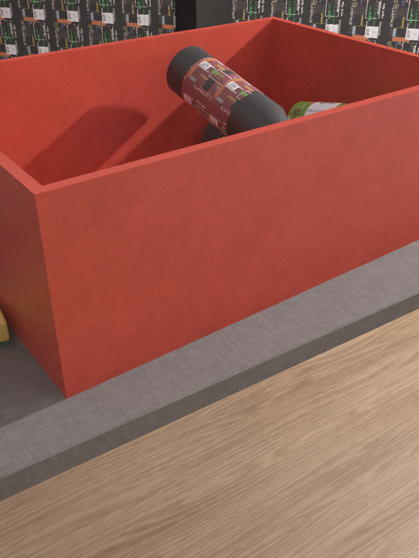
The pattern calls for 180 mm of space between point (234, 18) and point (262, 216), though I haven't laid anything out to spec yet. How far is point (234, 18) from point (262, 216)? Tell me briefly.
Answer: Around 3216 mm, point to point.
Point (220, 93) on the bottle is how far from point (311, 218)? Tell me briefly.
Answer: Straight line: 257 mm.
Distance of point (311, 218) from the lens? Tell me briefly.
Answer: It's 736 mm away.
